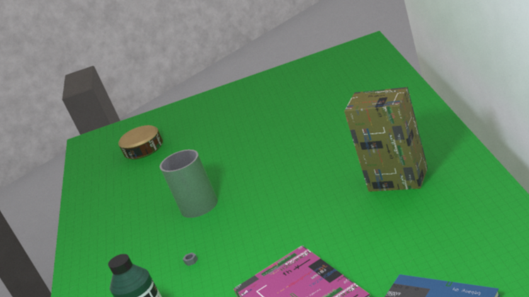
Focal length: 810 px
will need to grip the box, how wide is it About 0.3 feet
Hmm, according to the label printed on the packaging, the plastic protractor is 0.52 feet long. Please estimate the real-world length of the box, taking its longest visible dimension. About 0.5 feet
